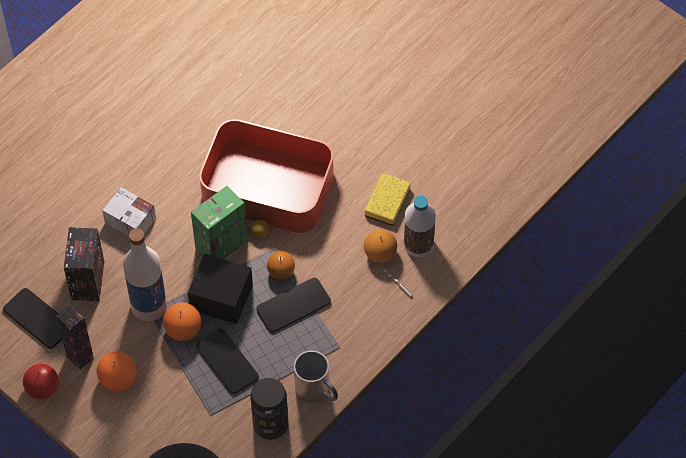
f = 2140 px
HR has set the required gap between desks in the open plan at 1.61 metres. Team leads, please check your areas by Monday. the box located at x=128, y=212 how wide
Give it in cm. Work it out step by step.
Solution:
Depth ≈ 460.6 cm
Endpoints: (109, 202), (149, 225)
Size in pixels = √((149 - 109)² + (225 - 202)²) = 46 px
Physical size = depth · size in pixels / focal length = 460.6 · 46 / 2140 = 9.9 cm
